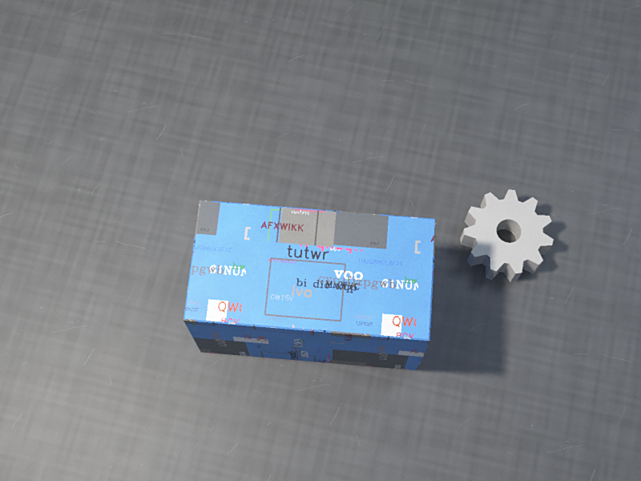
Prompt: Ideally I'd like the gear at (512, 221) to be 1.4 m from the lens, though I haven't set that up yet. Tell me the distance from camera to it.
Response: ~0.605 m

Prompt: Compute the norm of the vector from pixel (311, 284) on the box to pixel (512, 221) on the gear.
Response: ~0.148 m

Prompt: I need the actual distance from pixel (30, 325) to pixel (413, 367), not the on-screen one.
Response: ~0.231 m

